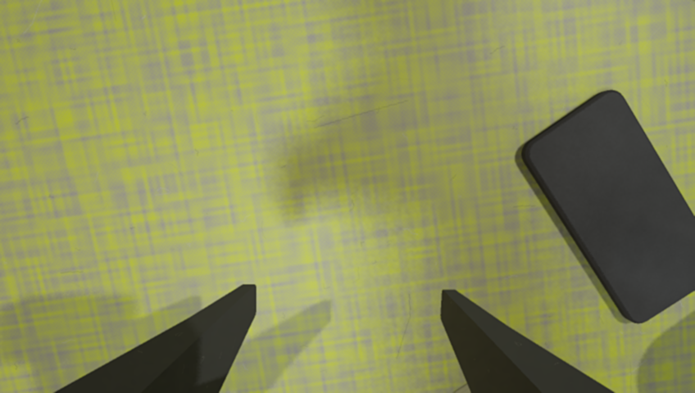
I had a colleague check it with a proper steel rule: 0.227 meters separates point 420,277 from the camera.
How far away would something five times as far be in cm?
113.5
